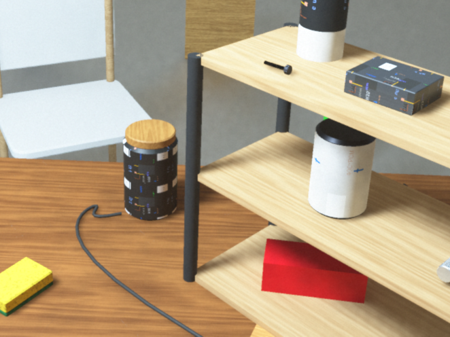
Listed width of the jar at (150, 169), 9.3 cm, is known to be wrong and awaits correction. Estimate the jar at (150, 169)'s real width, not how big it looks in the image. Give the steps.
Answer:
Distance ≈ 116.1 cm
Opposite edges: (124, 170), (177, 170)
Size in the image = 177 - 124 = 53 px
Focal length ≈ 710 px
Physical size = distance × size in the image / focal length = 116.1 × 53 / 710 = 8.7 cm
